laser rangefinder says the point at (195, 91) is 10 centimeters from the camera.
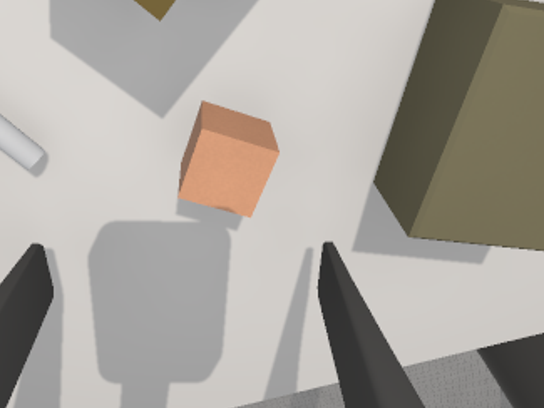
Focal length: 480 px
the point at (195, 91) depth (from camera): 10 centimeters
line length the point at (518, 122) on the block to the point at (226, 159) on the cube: 5 centimeters
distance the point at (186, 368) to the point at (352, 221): 7 centimeters
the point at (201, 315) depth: 13 centimeters
